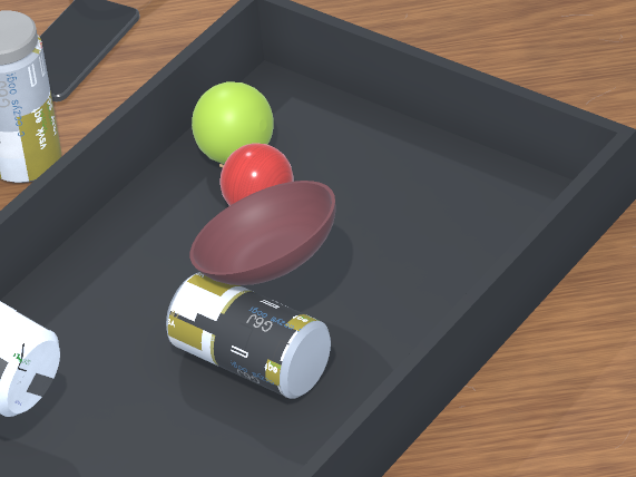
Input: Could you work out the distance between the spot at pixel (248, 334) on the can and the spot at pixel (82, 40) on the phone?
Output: It's about 0.5 meters.
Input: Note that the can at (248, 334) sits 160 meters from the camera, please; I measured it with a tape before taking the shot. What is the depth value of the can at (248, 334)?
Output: That 160 meters doesn't fit this picture. I'd estimate 2.26 meters.
